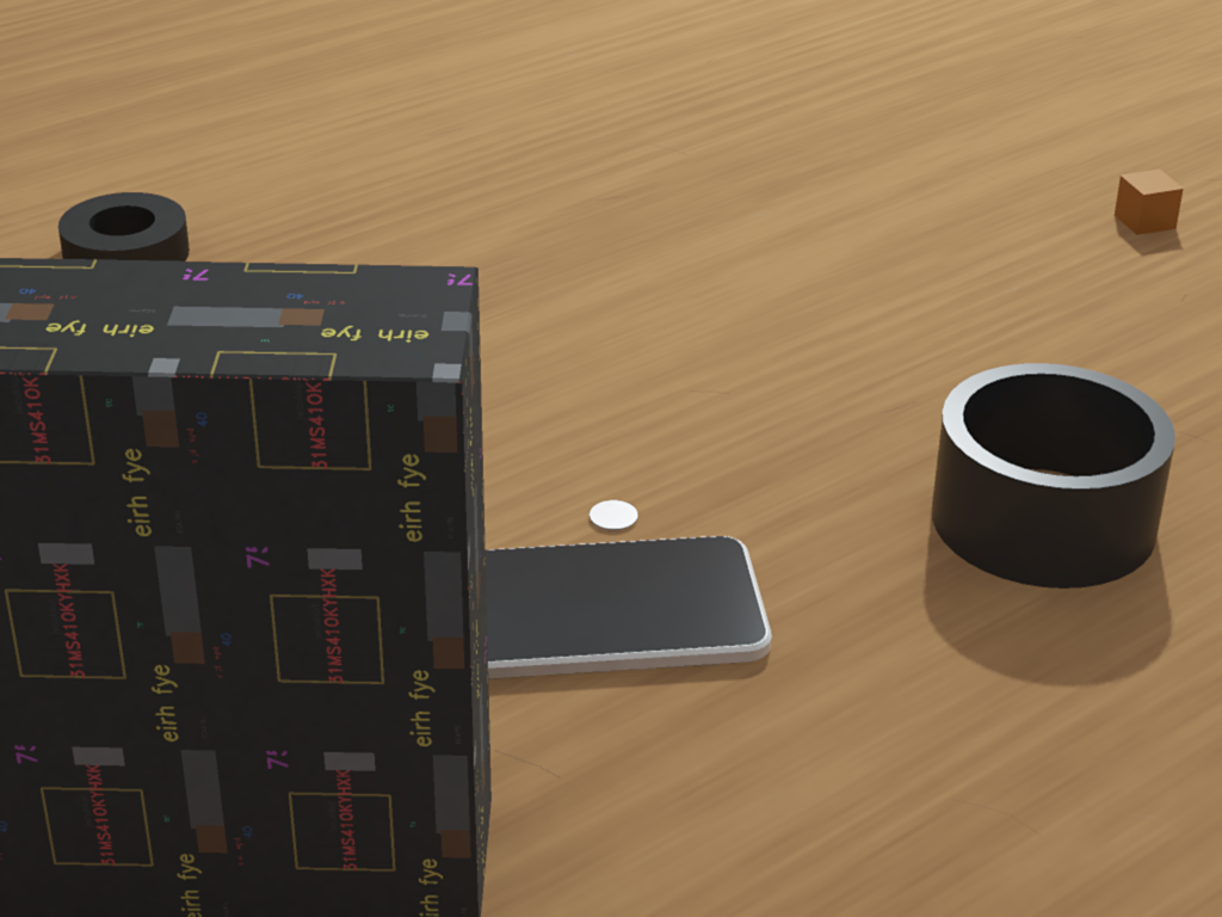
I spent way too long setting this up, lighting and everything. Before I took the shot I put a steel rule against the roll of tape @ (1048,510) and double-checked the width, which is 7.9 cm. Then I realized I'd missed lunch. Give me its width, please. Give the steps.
True span = 7.9 cm (as stated)
No estimate is needed, so the answer is 7.9 cm.
